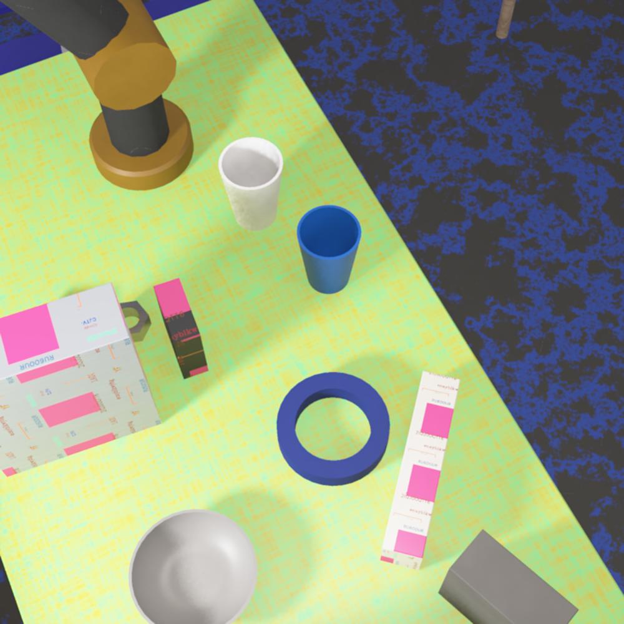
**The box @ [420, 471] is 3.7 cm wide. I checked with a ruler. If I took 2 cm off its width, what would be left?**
1.7 cm

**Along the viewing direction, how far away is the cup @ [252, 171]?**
113 cm

